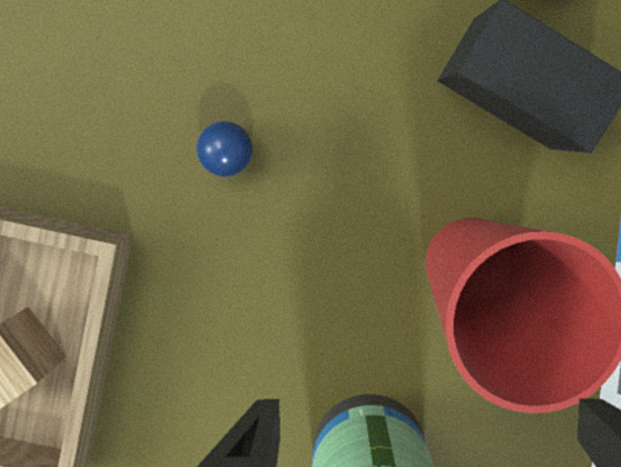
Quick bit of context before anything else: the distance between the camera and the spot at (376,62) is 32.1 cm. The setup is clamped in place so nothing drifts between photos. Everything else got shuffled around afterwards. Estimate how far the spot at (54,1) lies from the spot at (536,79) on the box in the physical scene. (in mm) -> around 254 mm
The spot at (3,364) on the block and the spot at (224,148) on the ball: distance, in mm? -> around 156 mm
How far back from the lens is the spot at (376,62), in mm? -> 321 mm
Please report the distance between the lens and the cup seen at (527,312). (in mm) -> around 302 mm
